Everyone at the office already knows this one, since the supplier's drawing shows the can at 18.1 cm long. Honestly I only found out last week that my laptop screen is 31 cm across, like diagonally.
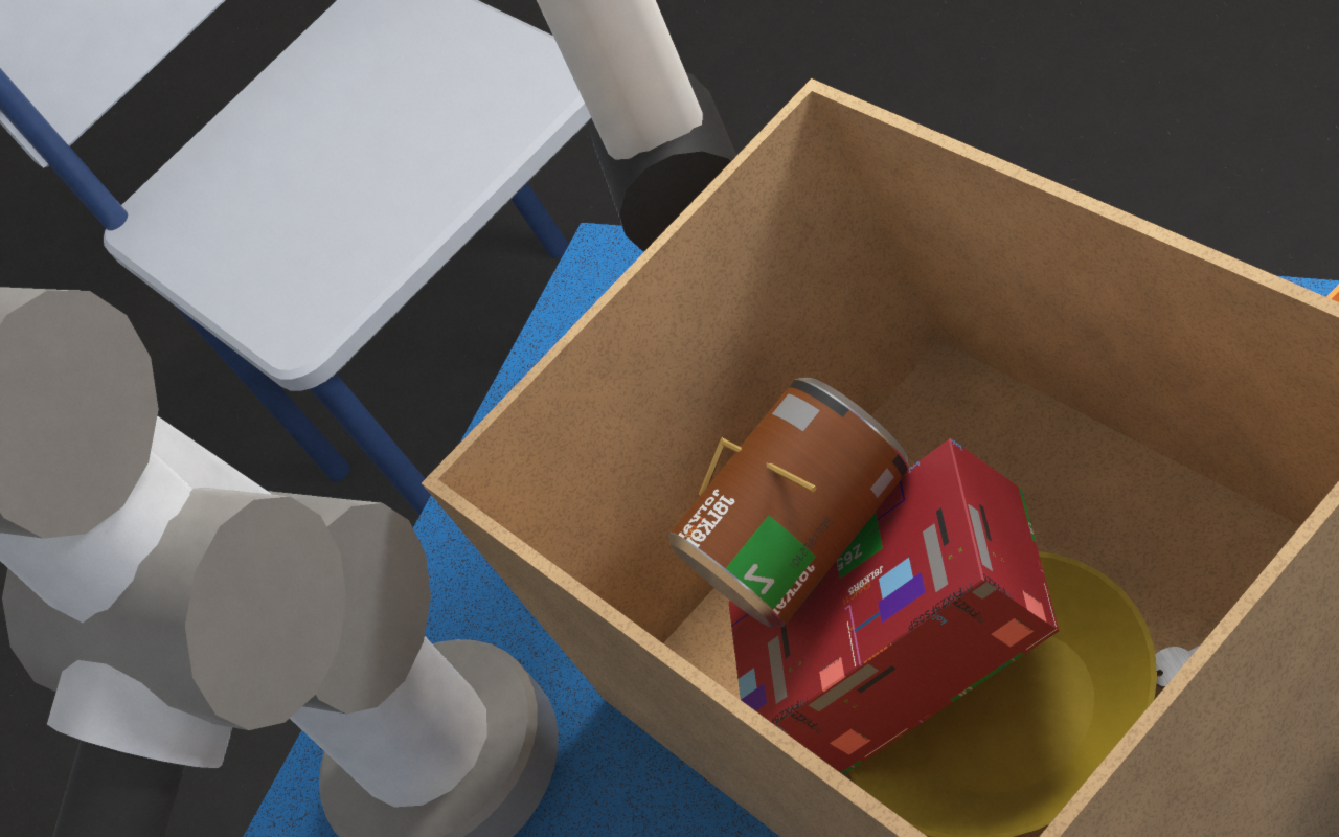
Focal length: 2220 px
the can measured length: 18.1 cm
